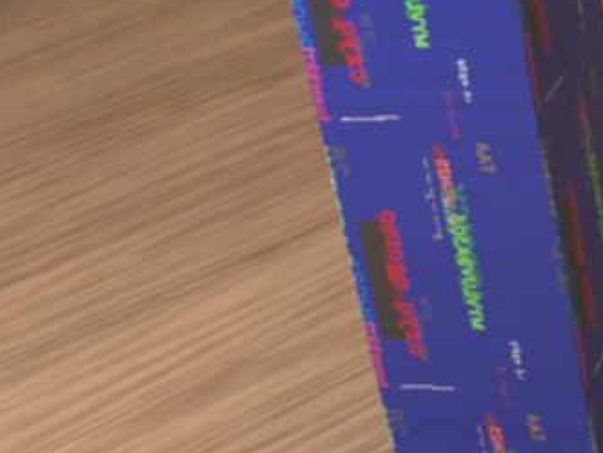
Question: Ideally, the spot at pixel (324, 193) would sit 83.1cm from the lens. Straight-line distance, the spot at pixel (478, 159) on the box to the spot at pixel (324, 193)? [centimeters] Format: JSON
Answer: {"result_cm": 30}

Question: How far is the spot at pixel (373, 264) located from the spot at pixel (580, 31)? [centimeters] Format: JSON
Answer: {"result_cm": 9.4}

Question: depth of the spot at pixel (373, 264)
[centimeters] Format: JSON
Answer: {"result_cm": 59.1}

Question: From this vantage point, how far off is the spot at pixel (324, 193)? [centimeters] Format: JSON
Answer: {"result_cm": 85.5}

